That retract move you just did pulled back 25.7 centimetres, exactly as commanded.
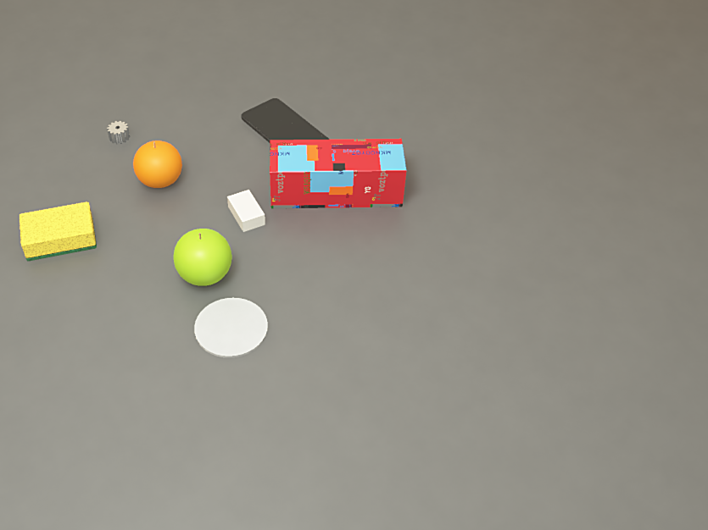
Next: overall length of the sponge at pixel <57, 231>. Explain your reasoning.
Distance from the camera: about 120.8 cm
Opposite edges: (21, 238), (93, 225)
Size in pixels = sqrt((93 - 21)^2 + (238 - 225)^2) = 73 px
Focal length: about 870 px
True size = distance from the camera * size in pixels / focal length = 120.8 * 73 / 870 = 10.1 cm
